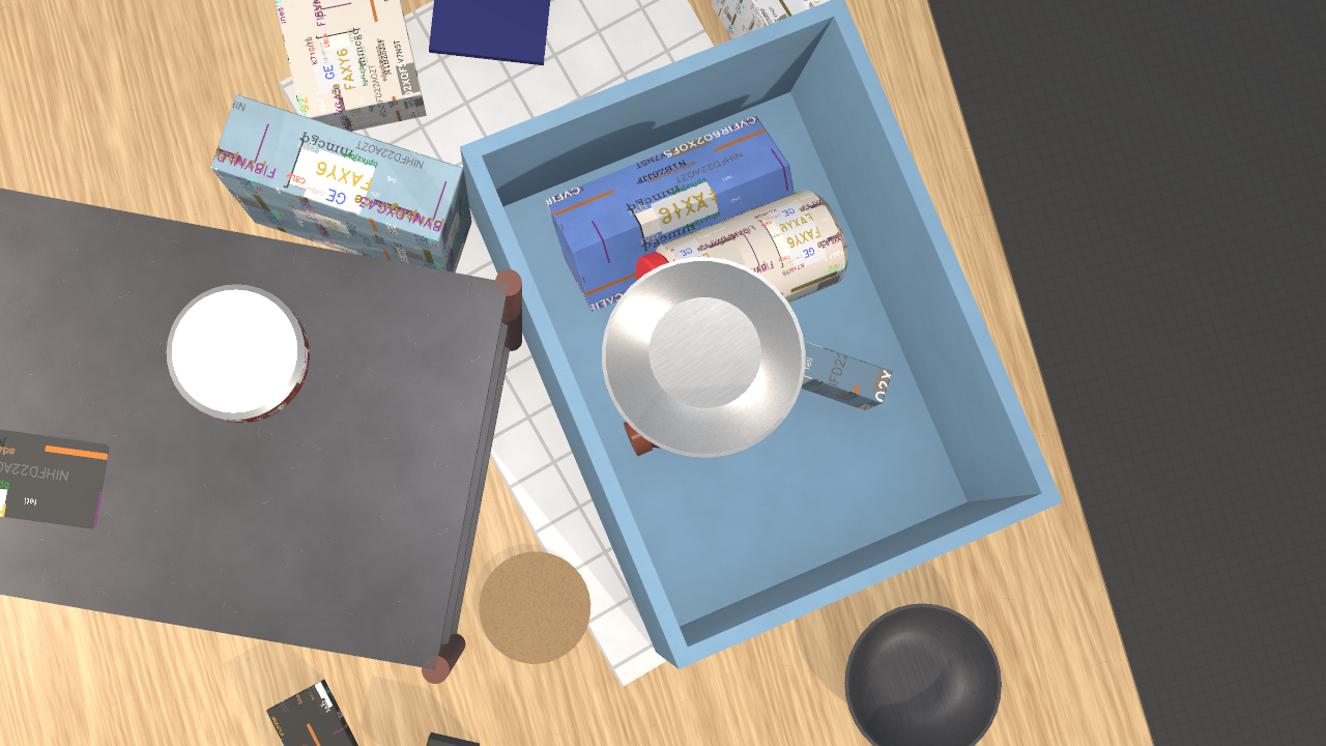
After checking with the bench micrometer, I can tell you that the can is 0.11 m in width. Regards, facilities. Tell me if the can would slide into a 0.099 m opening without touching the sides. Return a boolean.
false
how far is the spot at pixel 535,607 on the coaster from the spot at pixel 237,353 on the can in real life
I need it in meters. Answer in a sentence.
The Euclidean distance from the spot at pixel 237,353 on the can to the spot at pixel 535,607 on the coaster measures 0.545 m.
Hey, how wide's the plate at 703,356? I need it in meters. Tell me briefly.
For the plate at 703,356, the width is 0.19 m.
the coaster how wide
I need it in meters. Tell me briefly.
The true width of the coaster is 0.112 m.
